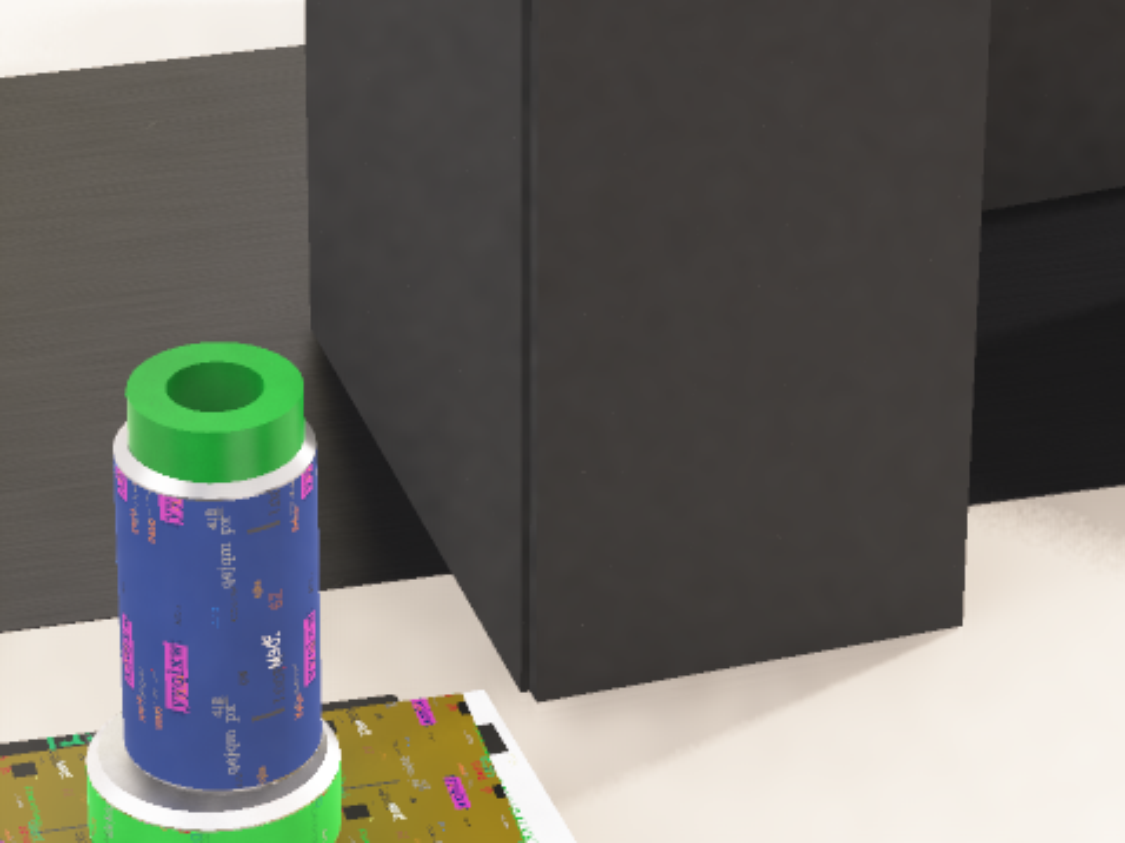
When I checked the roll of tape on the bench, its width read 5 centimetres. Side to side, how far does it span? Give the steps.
Physical size: about 5.0 cm (your figure)
So the width is 5.0 cm.
